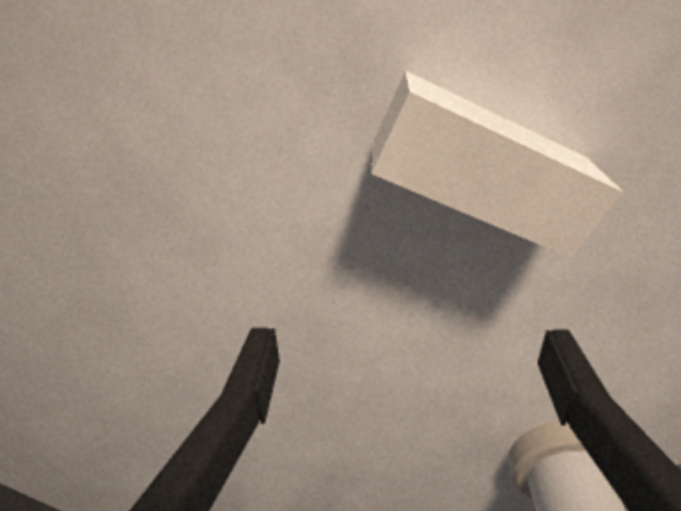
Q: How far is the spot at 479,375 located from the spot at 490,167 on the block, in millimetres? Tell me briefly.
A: They're about 196 mm apart.
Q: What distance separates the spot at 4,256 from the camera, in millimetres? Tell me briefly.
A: 322 mm, roughly.
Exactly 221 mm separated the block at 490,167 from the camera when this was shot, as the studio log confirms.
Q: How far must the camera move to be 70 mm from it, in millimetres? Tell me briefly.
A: That would be 151 mm.
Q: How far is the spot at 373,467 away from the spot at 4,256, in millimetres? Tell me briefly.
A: 346 mm
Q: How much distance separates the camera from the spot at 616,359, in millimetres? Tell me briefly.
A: The depth is 345 mm.
